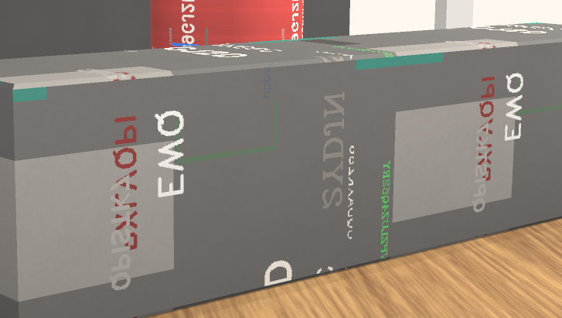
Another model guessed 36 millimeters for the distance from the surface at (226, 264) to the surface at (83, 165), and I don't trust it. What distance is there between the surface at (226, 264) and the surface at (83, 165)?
38 millimeters

